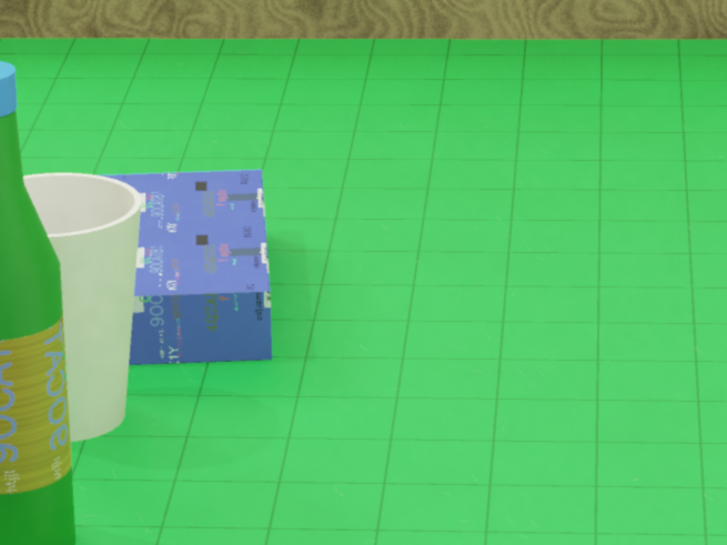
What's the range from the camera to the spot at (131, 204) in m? About 1.67 meters.
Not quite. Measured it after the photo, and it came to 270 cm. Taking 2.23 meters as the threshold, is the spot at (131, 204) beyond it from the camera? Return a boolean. True
